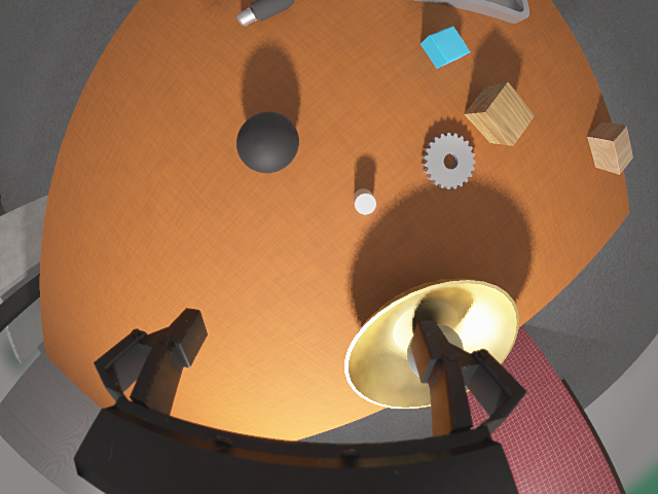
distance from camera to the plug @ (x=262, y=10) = 12.6 centimetres
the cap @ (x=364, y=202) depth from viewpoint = 18.2 centimetres
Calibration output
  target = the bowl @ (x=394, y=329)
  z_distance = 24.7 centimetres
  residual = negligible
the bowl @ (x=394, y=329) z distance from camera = 24.7 centimetres
